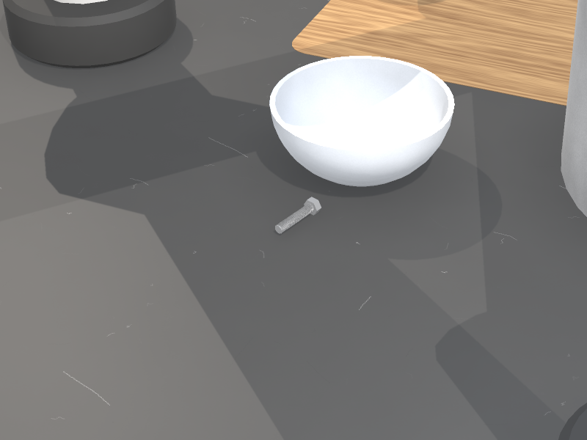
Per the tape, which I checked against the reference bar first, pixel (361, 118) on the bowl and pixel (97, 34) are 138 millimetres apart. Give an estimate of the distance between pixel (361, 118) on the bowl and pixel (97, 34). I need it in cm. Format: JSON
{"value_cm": 13.8}

